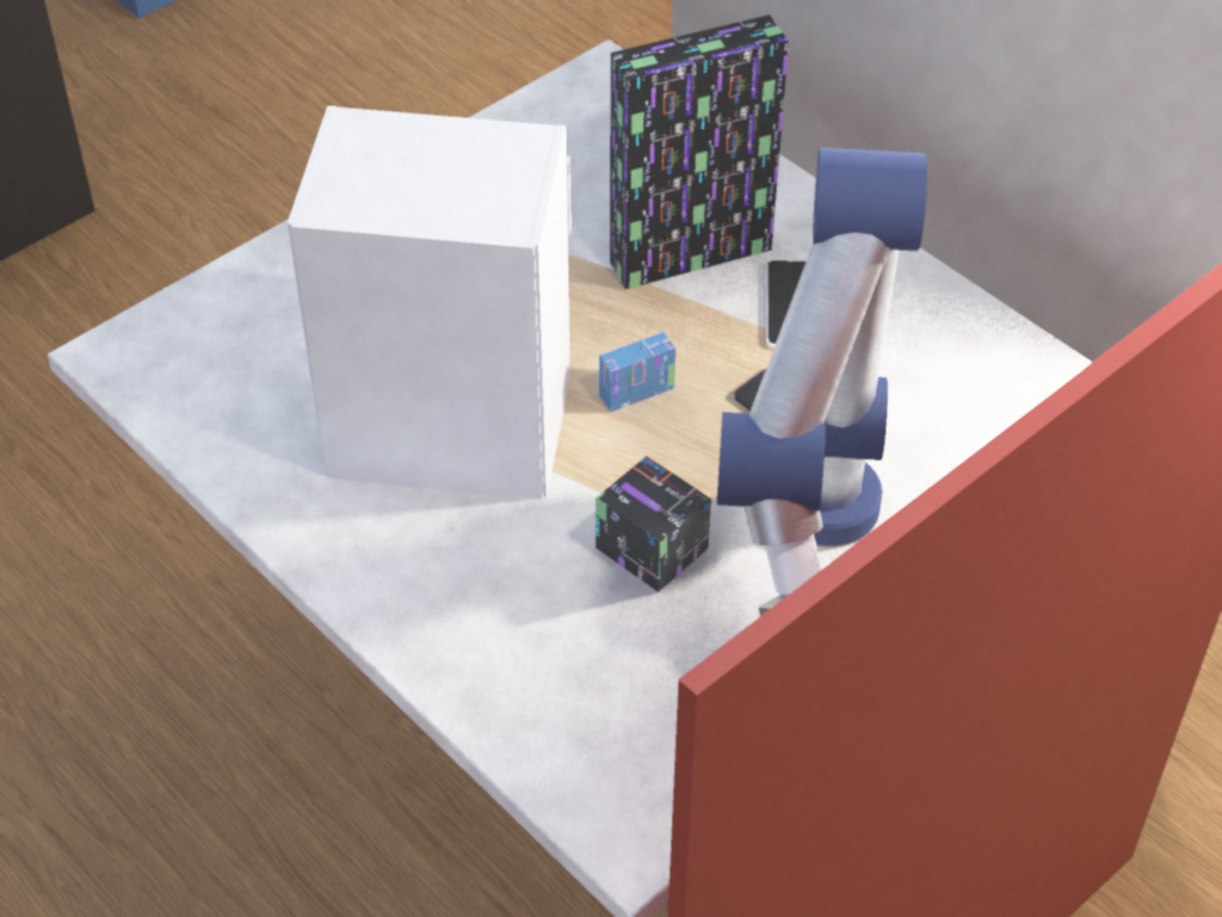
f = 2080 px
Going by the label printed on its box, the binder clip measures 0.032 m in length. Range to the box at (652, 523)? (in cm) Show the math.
Physical size ~ 12.3 cm
Edges: (605, 489), (699, 555)
Size in the image = sqrt((699 - 605)**2 + (555 - 489)**2) = 115 px
Depth = focal length * physical size / size in the image = 2080 * 12.3 / 115 = 222.5 cm
